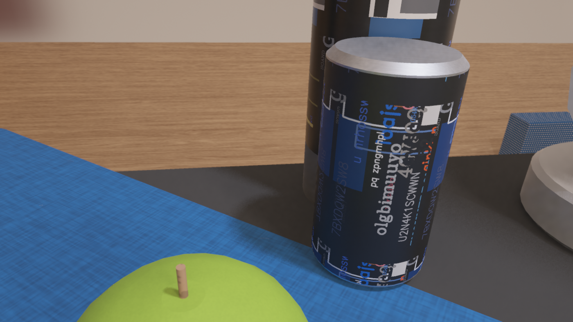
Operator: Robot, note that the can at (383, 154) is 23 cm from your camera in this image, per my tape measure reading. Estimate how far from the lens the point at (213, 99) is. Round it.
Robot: approx. 348 cm
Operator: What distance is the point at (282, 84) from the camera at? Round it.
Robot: approx. 393 cm
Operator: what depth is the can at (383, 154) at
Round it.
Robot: 23 cm
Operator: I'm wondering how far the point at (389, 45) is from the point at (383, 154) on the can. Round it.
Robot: approx. 7 cm
